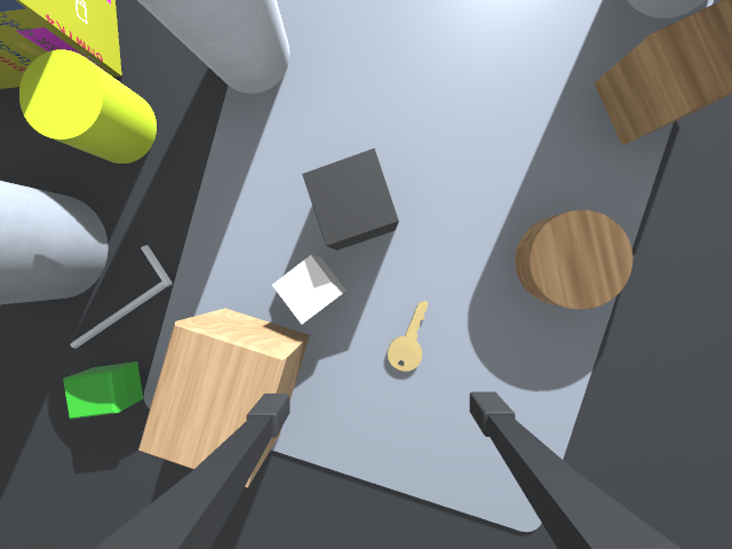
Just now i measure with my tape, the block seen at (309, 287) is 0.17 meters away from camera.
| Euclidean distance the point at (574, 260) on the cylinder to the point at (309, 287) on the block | 0.15 meters |
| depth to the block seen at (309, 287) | 0.17 meters |
